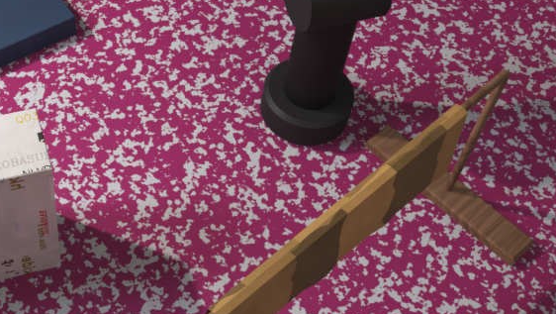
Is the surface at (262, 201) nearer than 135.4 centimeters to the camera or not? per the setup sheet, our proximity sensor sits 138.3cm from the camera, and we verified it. Yes.
